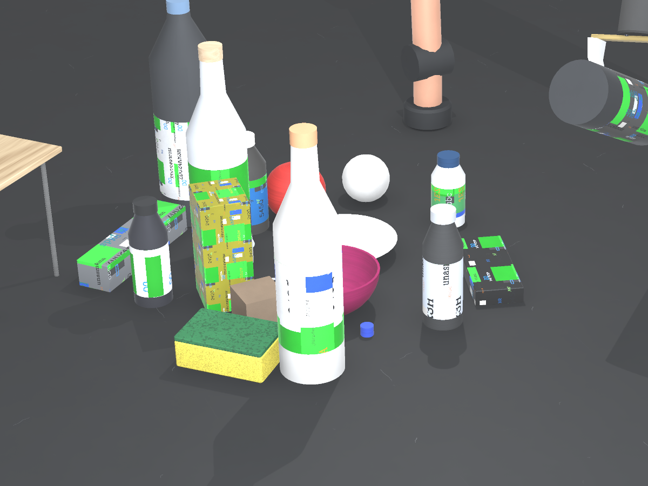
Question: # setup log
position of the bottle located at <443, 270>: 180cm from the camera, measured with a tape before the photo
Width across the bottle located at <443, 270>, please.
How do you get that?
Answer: Depth: about 180.0 cm (as stated)
Endpoints: (422, 267), (463, 267)
Apparent span = 463 - 422 = 41 px
Focal length: about 1560 px
Real span = depth * apparent span / focal length = 180.0 * 41 / 1560 = 4.7 cm
